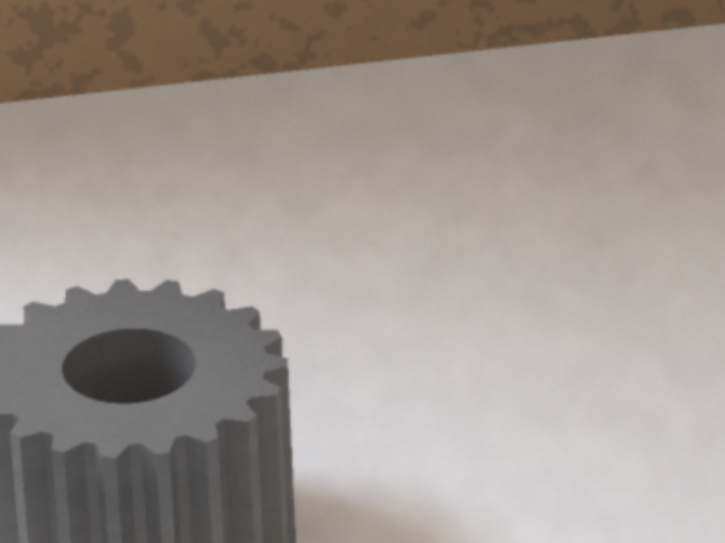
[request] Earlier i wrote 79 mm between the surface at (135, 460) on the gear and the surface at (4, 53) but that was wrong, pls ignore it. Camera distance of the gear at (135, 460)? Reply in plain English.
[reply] The depth of the gear at (135, 460) is 448 mm.
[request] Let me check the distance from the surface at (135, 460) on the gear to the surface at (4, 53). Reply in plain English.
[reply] Going straight from the surface at (135, 460) on the gear to the surface at (4, 53) covers 92 mm.
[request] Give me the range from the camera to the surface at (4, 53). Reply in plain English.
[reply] The camera sees the surface at (4, 53) at a depth of 530 mm.
